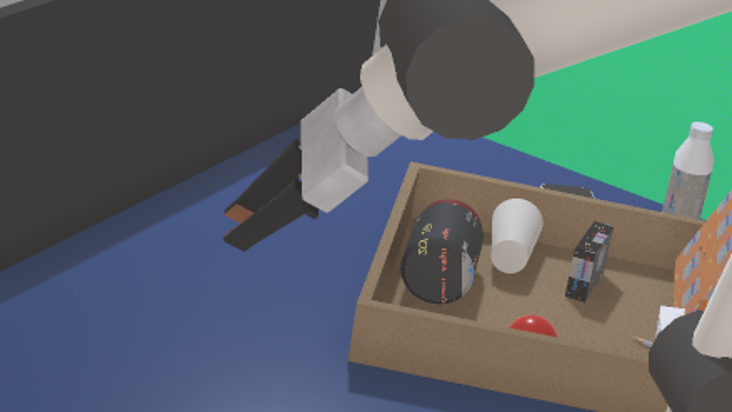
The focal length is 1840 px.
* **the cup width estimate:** 0.06 m
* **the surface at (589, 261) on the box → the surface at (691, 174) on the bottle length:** 0.29 m
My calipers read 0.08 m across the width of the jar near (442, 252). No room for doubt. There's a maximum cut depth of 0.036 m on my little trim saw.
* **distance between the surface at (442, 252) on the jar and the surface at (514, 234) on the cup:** 0.13 m
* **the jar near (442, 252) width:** 0.08 m
